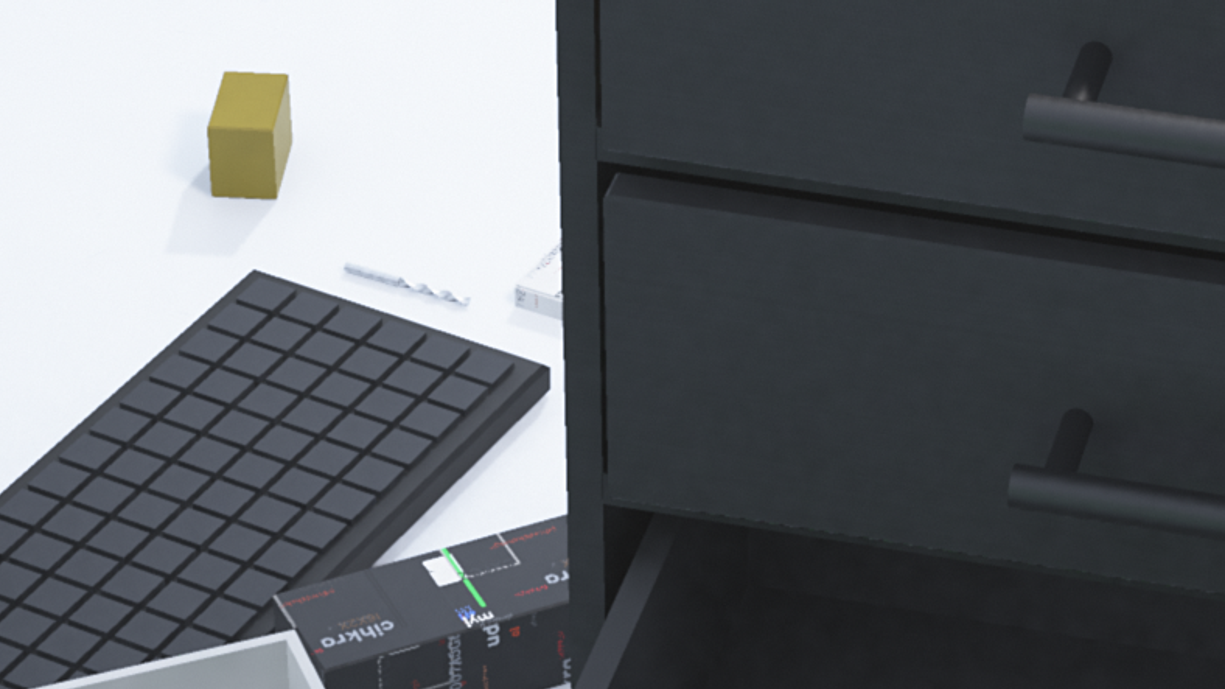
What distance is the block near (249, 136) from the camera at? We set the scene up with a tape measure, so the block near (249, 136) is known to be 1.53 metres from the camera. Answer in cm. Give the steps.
Depth = 153.0 cm (from the question)
There's nothing to calculate: the depth is 153.0 cm.
